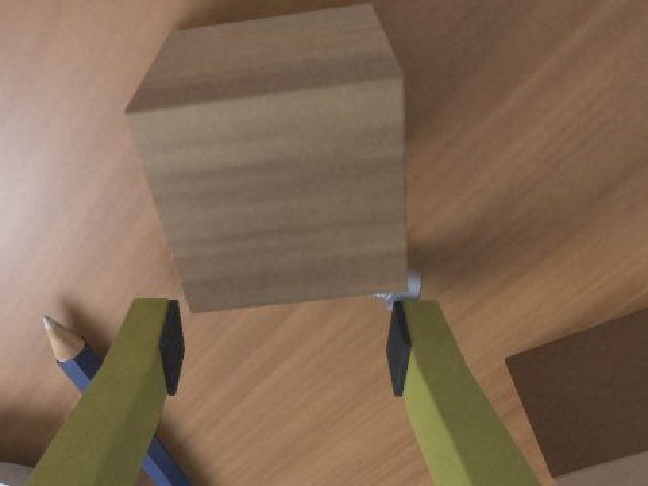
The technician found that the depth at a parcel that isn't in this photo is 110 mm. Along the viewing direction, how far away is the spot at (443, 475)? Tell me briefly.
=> Roughly 115 mm from the viewpoint.
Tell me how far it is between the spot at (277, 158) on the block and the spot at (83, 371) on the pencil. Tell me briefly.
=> My estimate is 106 mm.
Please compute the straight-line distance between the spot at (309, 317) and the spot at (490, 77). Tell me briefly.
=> Looks like 80 mm.
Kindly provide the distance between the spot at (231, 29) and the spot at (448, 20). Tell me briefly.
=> They're about 43 mm apart.
